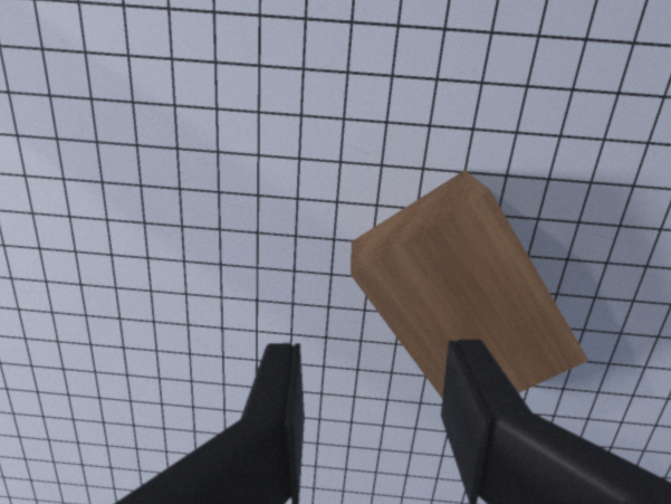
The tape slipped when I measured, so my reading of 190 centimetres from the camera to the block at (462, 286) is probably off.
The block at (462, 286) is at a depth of 16.6 centimetres.
